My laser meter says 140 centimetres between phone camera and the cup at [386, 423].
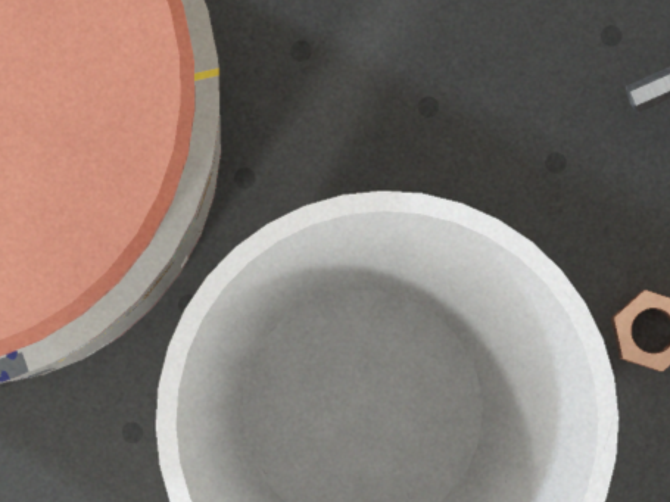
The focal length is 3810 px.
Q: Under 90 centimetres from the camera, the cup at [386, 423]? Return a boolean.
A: false
